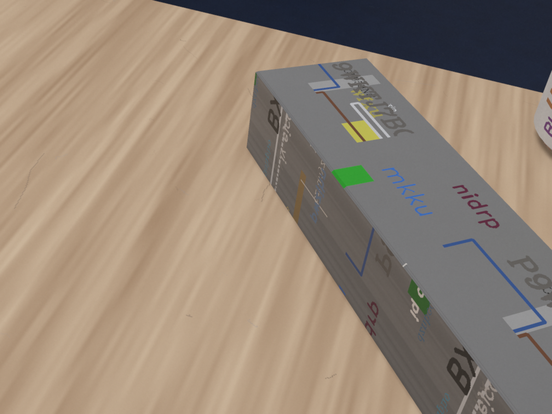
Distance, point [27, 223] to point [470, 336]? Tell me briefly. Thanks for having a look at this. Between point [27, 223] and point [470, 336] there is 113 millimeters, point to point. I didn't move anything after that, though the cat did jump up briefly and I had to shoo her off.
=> According to the information above, 113 millimeters.
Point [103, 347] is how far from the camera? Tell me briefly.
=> It's 173 millimeters away.
